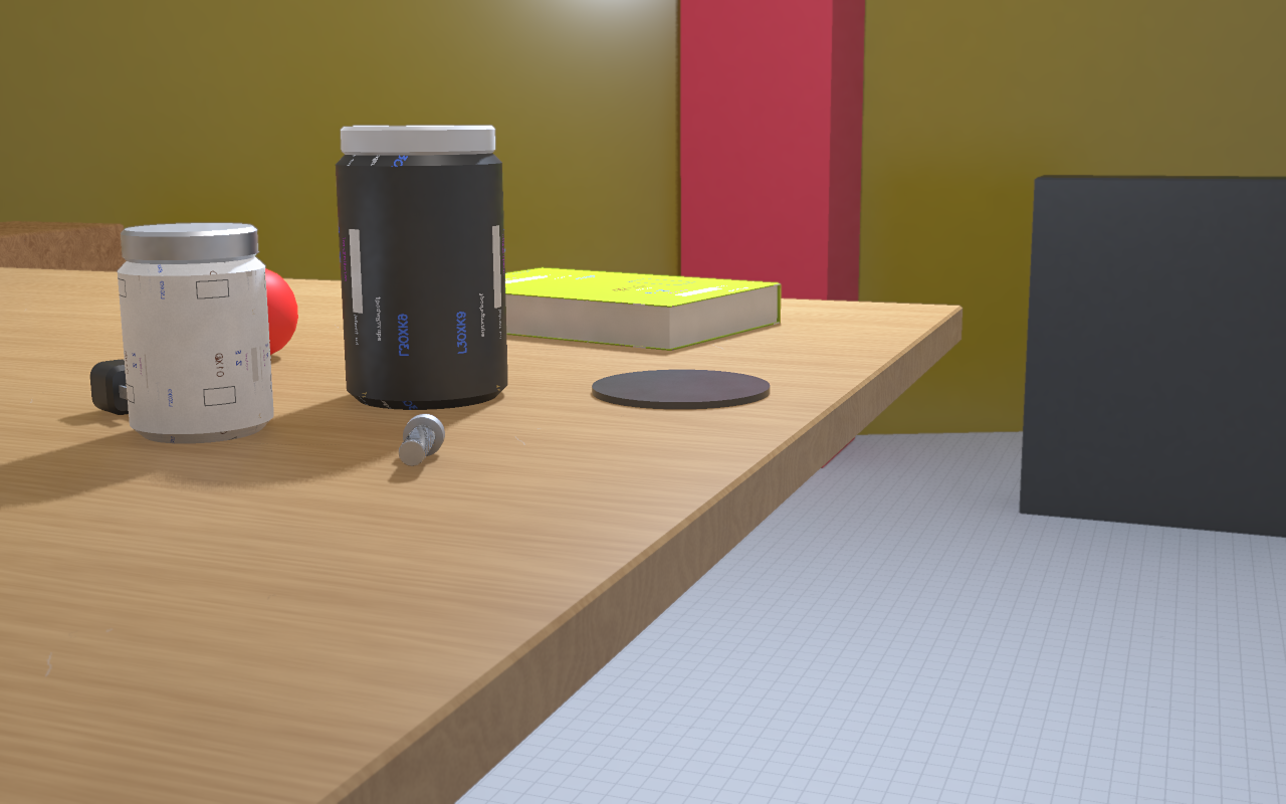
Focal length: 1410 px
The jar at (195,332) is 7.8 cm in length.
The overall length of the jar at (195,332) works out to 7.8 cm.
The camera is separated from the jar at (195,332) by 49.9 cm.
